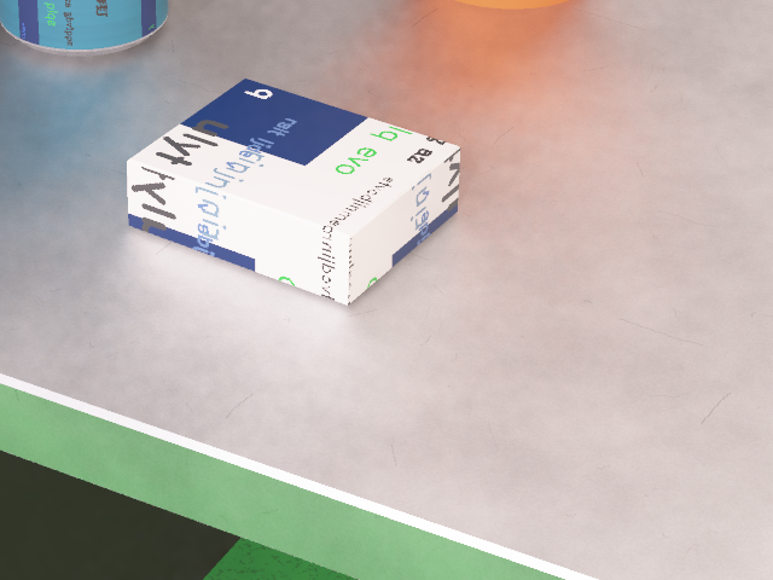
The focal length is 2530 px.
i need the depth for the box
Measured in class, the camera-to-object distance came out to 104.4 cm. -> 104.4 cm
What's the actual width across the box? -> ~12.4 cm
